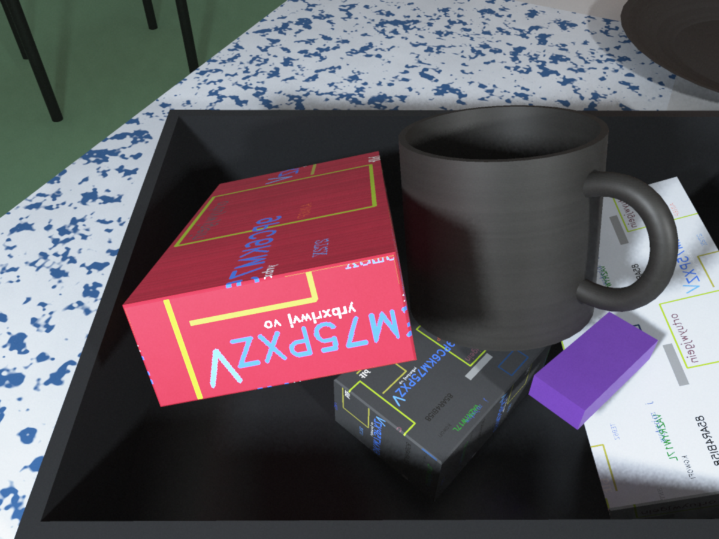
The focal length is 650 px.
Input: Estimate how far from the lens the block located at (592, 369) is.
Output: 27.3 centimeters
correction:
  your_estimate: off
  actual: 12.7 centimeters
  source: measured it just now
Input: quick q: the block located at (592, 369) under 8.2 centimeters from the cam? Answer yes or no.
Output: no
